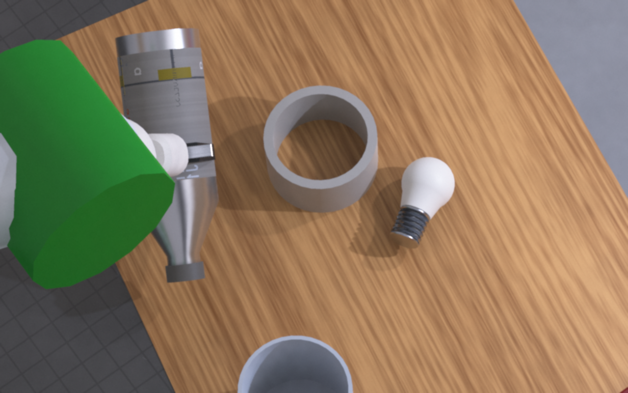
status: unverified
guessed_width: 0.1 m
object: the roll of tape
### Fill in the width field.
0.09 m

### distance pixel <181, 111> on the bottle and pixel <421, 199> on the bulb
0.21 m

